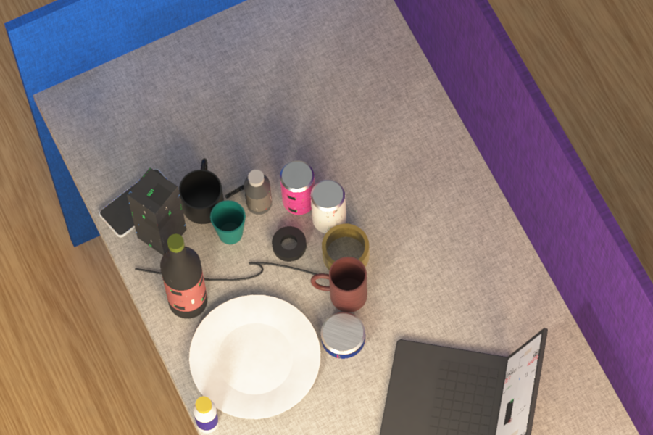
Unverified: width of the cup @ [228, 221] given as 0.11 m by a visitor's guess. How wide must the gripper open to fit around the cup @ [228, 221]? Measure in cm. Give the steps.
Depth ≈ 500.6 cm
Edge pixels: (211, 222), (244, 222)
Size in pixels = 244 - 211 = 33 px
Focal length ≈ 2580 px
Real size = depth * size in pixels / focal length = 500.6 * 33 / 2580 = 6.4 cm
